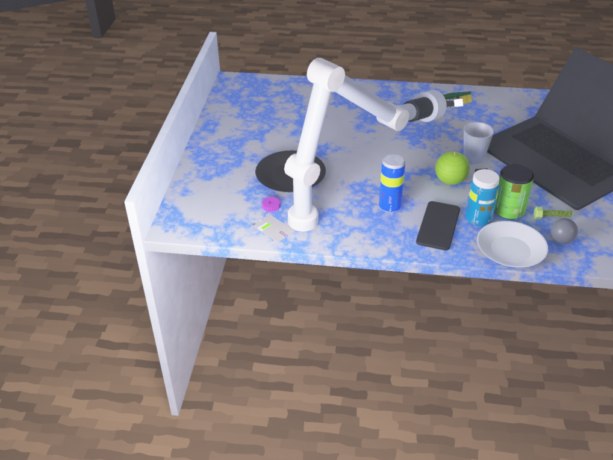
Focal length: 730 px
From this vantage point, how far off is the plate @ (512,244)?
I'd estimate 1.62 metres.
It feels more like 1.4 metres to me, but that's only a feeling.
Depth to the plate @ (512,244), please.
Approximately 1.62 metres.
